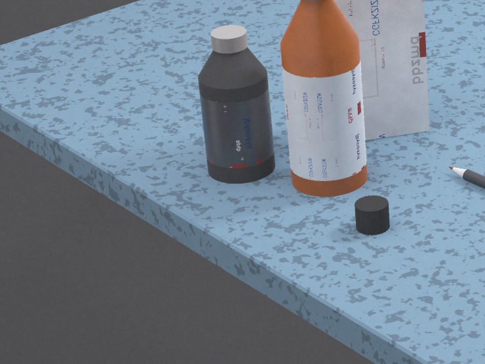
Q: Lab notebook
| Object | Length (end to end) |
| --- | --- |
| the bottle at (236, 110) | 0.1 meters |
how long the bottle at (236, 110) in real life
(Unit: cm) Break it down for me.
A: True size ≈ 10.0 cm (as stated)
Answer: 10.0 cm
